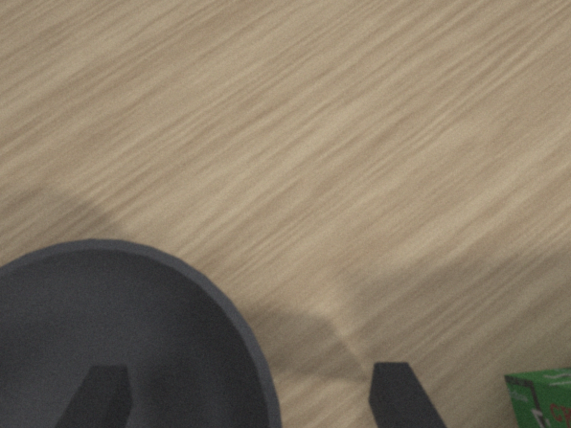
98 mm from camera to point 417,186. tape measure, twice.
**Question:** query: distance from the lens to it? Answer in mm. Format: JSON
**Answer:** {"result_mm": 98}

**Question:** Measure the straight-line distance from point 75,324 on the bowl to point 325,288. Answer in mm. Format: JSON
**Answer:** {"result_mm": 60}

